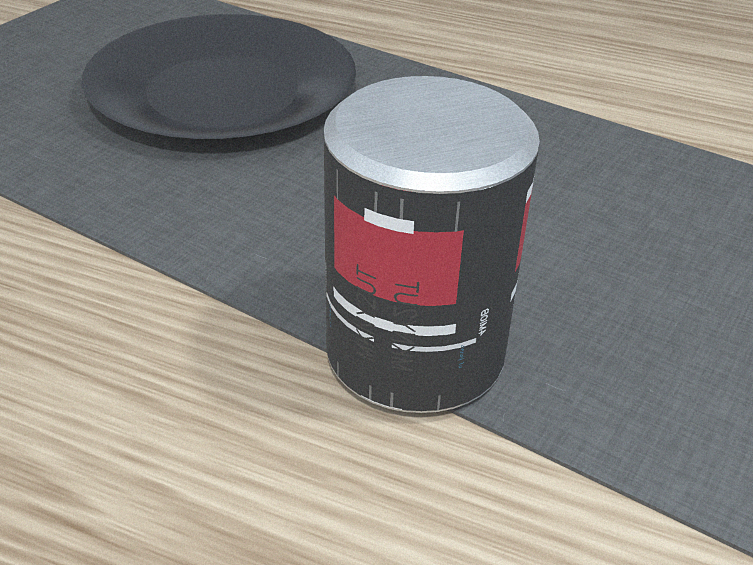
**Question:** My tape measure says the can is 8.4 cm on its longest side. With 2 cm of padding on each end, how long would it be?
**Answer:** 12.4 cm

